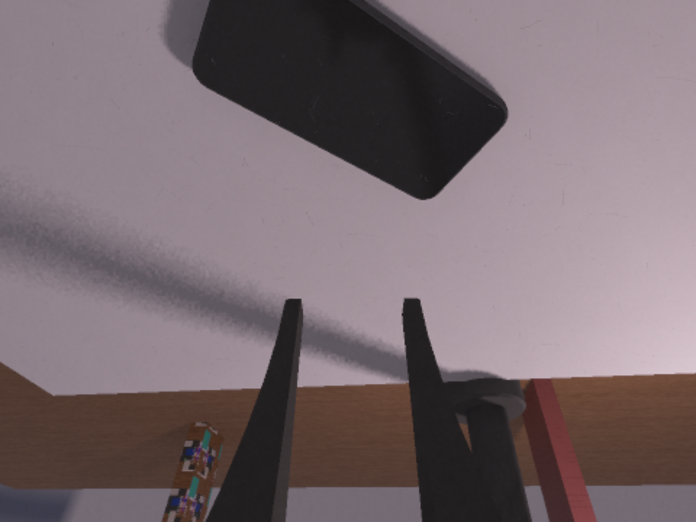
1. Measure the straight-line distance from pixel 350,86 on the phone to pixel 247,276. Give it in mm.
181 millimeters
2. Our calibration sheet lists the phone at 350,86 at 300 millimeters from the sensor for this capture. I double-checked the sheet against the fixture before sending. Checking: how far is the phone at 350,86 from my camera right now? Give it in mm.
300 millimeters
